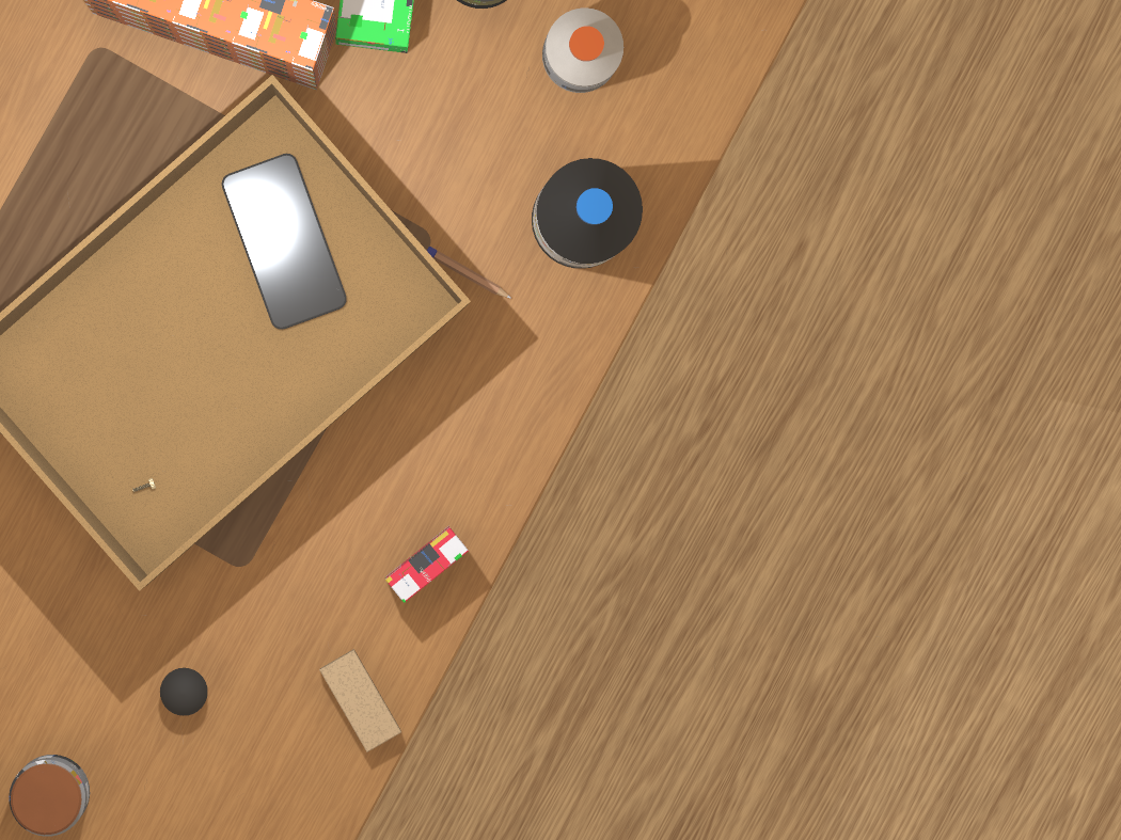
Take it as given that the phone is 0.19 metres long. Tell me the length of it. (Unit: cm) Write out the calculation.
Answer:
Physical span ≈ 19.0 cm (as stated)
So the length is 19.0 cm.
